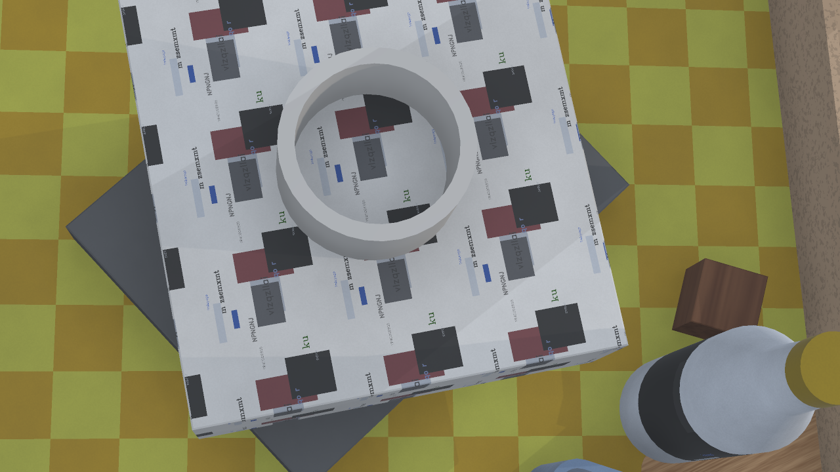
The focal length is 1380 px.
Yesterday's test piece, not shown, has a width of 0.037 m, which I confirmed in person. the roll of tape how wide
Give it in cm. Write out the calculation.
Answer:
Distance from the camera ≈ 63.1 cm
Endpoints: (276, 148), (476, 158)
Span in the image = √((476 - 276)² + (158 - 148)²) = 200 px
Actual span = distance from the camera · span in the image / focal length = 63.1 · 200 / 1380 = 9.1 cm
